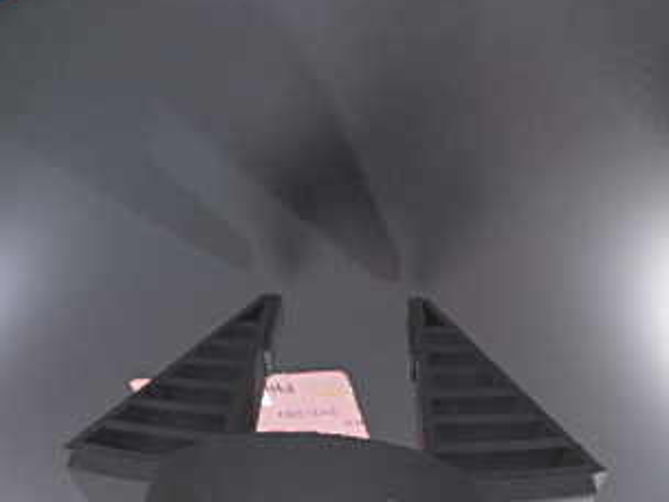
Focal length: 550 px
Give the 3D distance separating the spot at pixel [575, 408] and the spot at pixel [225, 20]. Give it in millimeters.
167 millimeters
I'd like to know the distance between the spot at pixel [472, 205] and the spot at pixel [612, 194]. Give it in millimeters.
39 millimeters
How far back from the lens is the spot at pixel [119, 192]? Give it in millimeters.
153 millimeters
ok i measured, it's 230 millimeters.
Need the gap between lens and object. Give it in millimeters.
230 millimeters
